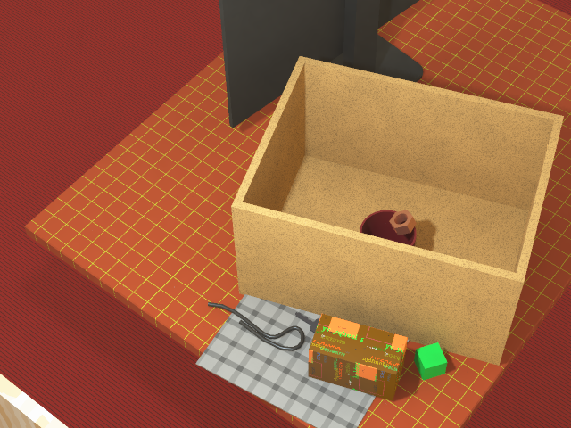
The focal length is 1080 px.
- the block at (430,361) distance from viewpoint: 1.5 m
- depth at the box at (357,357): 1.5 m
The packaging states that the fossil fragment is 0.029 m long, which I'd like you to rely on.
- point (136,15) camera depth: 3.4 m
